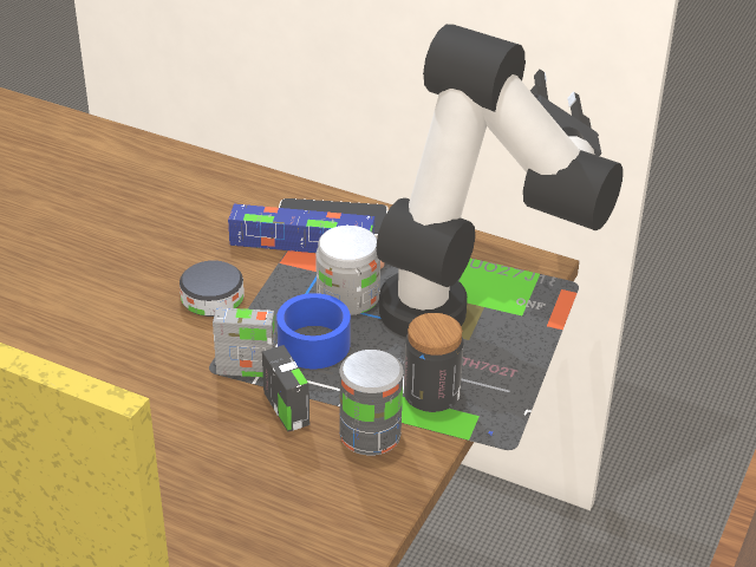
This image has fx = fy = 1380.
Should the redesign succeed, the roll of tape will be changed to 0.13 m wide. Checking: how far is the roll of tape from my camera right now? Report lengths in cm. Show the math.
True size ~ 9.0 cm
Endpoints: (278, 330), (349, 330)
Size in pixels = 349 - 278 = 71 px
Depth = focal length * true size / size in pixels = 1380 * 9.0 / 71 = 174.9 cm
